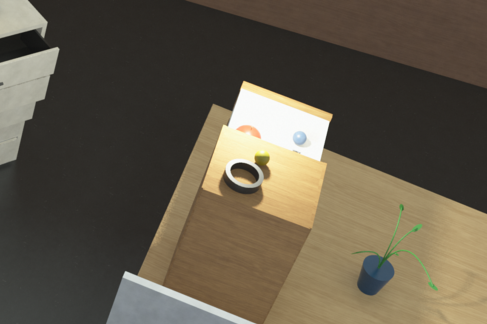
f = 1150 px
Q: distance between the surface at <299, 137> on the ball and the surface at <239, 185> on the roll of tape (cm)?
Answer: A string stretched from the surface at <299, 137> on the ball to the surface at <239, 185> on the roll of tape would measure 41 cm.
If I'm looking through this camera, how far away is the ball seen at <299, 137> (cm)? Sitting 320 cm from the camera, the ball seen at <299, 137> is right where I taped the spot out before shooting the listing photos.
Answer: The camera sees the ball seen at <299, 137> at a depth of 320 cm.
